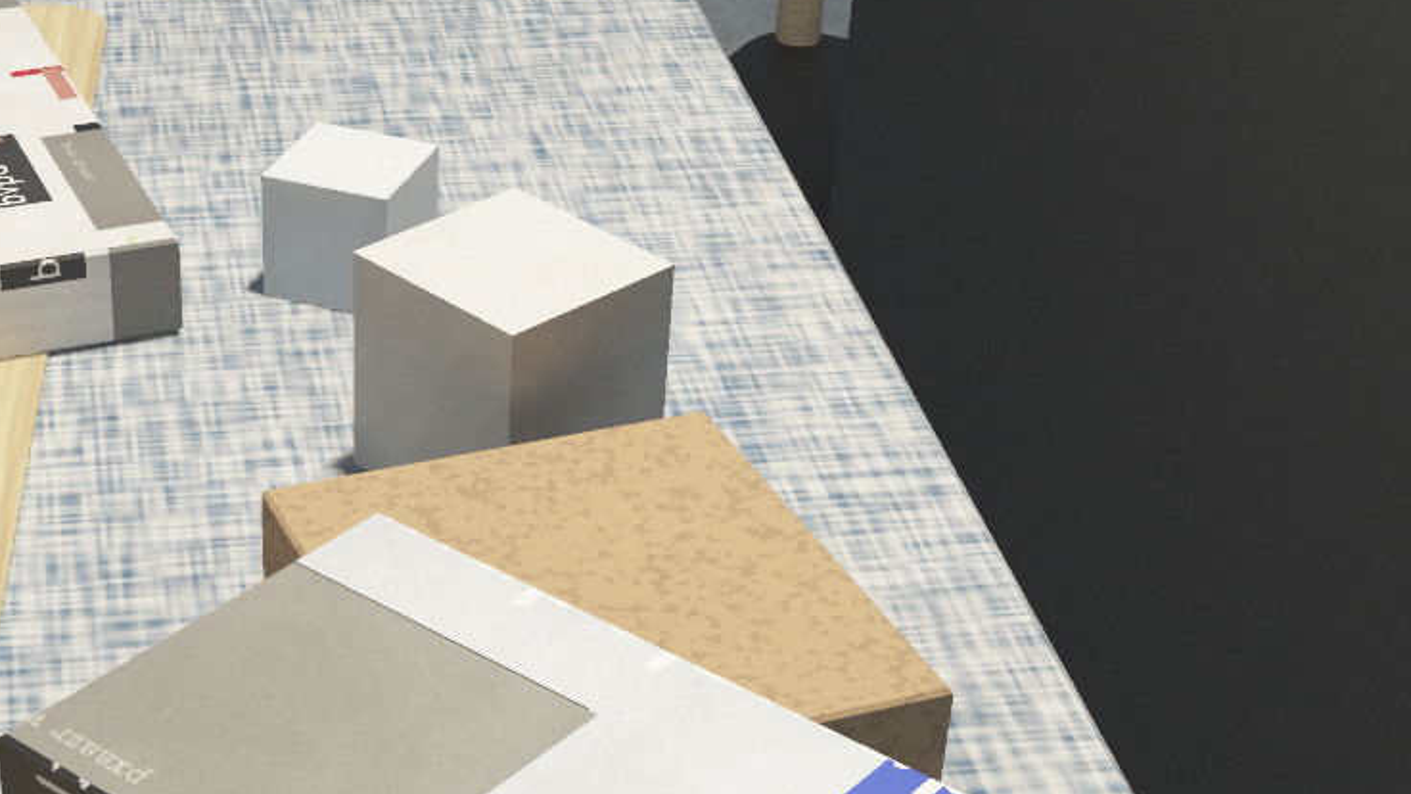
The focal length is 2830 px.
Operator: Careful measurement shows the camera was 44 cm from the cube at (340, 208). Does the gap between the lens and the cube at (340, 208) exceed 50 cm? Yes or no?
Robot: No.
